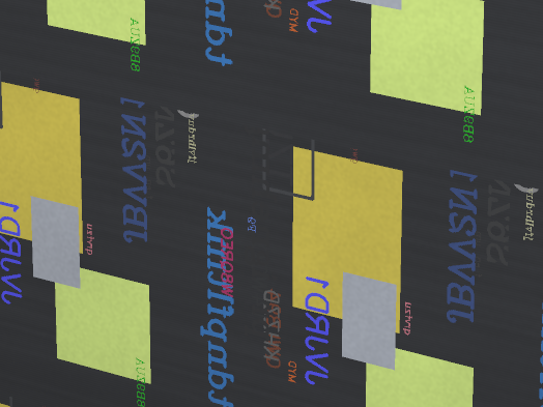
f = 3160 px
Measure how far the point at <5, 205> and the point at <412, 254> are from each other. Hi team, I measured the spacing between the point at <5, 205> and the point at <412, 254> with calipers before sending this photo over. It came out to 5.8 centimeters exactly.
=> 5.8 centimeters
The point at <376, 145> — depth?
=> roughly 36.1 centimeters
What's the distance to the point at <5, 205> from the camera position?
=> roughly 39.3 centimeters
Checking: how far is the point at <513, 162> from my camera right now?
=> roughly 35.2 centimeters
